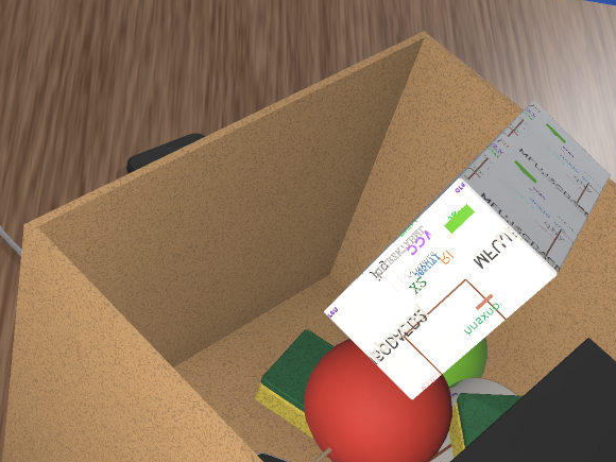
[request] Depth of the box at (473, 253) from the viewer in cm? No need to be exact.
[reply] 54
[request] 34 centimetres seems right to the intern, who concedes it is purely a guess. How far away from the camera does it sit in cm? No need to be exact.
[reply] 54
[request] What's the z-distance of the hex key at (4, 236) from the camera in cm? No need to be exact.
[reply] 88
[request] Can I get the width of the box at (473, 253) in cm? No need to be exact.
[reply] 6
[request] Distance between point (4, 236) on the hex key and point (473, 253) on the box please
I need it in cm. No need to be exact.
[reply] 43
